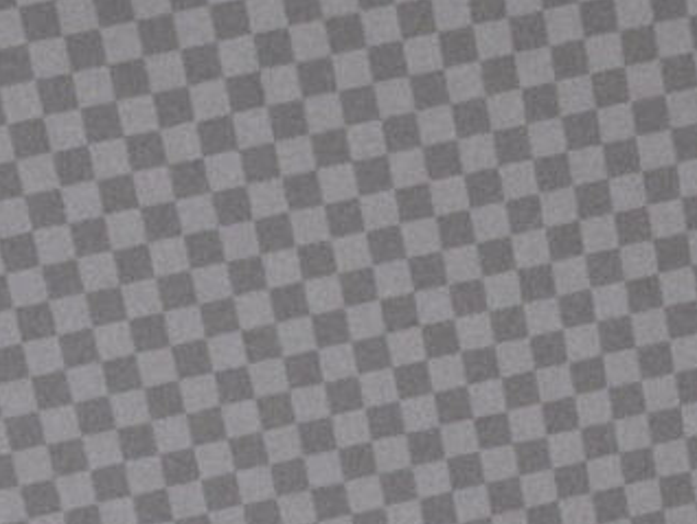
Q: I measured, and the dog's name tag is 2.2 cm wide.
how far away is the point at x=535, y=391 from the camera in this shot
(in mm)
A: 312
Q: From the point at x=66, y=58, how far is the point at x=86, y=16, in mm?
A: 11
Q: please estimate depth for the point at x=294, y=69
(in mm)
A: 286
